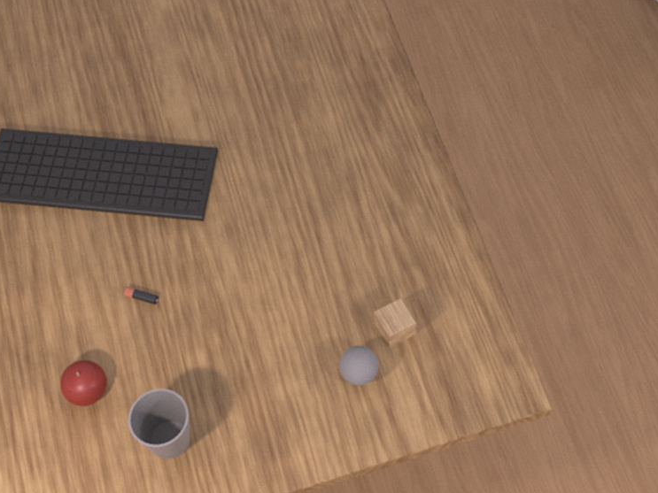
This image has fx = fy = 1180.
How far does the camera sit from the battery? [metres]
About 1.78 m.
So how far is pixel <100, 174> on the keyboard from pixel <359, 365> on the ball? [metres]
About 0.53 m.
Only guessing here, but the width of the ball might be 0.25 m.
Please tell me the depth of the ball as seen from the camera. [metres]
About 1.68 m.
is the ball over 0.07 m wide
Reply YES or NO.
NO.
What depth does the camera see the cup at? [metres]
About 1.69 m.
